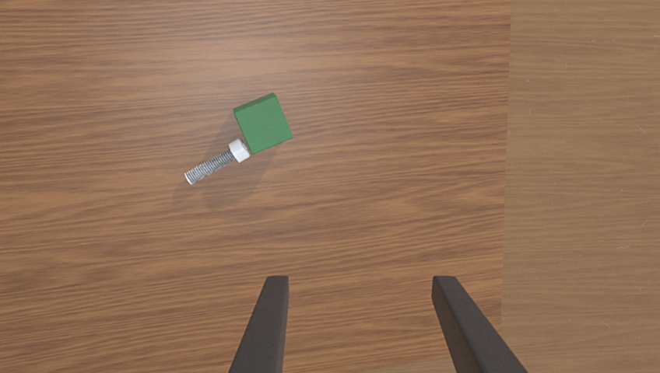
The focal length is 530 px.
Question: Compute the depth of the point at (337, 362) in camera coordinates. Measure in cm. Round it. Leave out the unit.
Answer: 46

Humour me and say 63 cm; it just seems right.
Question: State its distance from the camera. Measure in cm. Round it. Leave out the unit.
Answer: 46

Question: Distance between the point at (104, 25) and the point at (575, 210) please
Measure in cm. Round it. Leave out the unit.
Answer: 40

